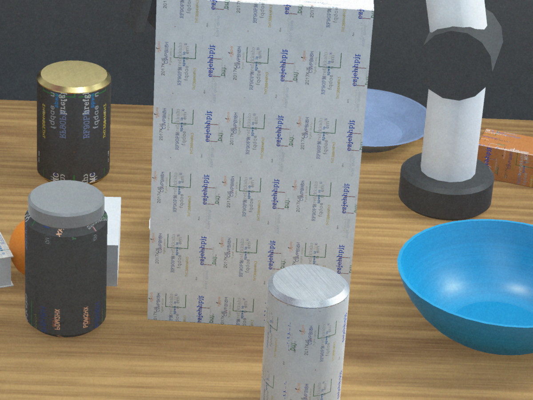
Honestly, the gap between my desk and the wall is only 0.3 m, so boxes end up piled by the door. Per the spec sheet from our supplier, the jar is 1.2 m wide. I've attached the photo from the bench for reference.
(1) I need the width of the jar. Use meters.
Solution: 1.2 m can't be right. It looks like about 0.07 m.
